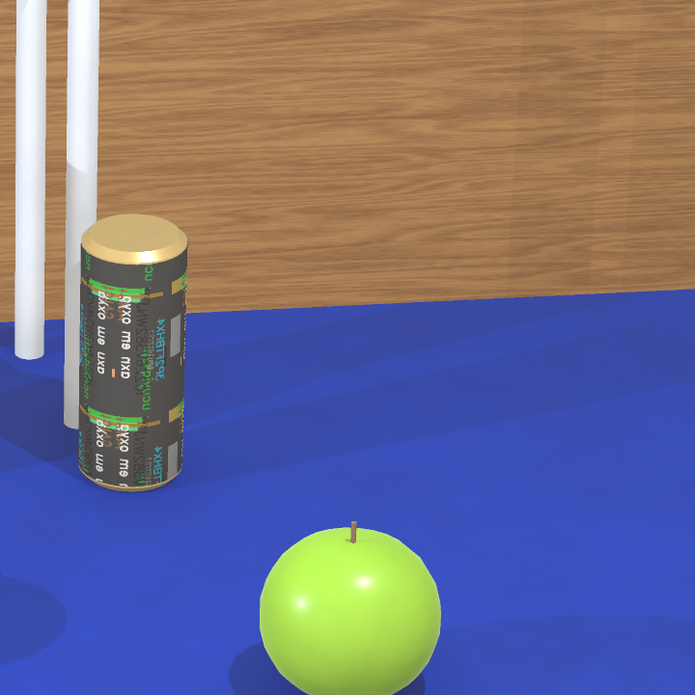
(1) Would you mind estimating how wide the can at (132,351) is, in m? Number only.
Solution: 0.05
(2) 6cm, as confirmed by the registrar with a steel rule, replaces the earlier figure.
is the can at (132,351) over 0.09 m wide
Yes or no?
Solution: no
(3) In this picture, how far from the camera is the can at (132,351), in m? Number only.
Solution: 2.48
